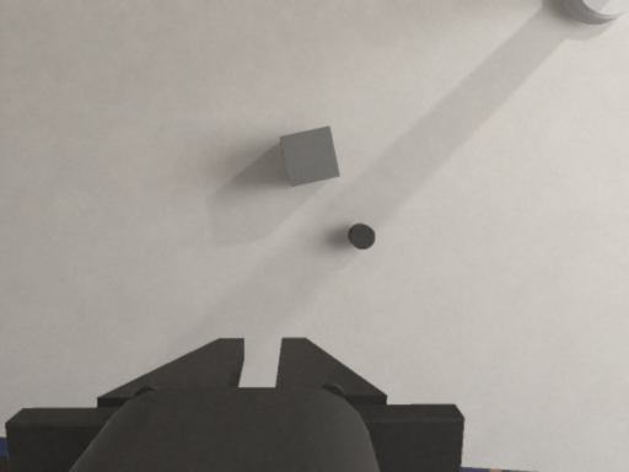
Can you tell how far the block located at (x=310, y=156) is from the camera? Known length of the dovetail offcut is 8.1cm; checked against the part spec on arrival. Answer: 38.6cm
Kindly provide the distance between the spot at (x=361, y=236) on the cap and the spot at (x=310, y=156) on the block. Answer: 10.4cm
